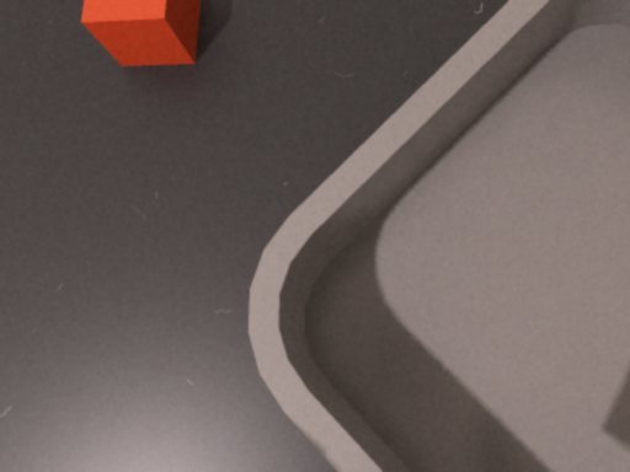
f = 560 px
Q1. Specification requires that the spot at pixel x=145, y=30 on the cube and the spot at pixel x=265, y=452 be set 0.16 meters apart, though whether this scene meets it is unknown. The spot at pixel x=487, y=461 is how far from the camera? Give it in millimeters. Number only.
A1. 154

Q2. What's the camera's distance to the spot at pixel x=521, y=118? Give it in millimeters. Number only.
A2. 173

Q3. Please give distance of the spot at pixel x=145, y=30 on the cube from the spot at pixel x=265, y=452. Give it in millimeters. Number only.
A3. 136

